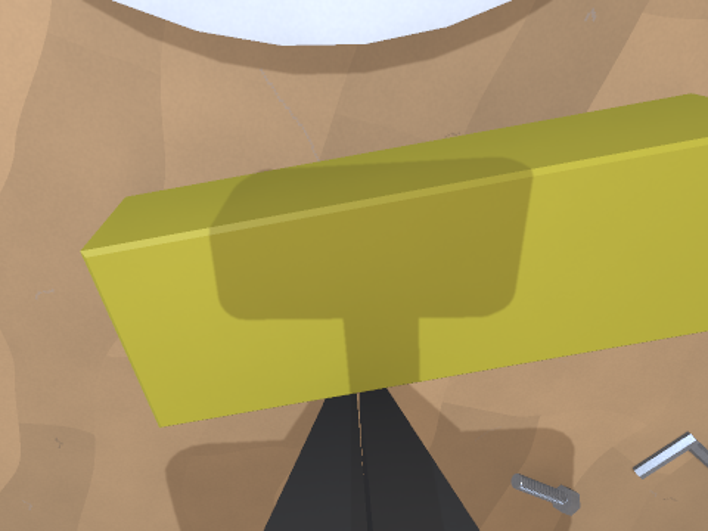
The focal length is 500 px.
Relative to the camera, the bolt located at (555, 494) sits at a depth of 169mm.
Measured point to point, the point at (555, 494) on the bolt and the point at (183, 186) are 151mm apart.
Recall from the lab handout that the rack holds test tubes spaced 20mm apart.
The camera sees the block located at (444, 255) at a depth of 94mm.
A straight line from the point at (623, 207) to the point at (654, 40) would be 43mm long.
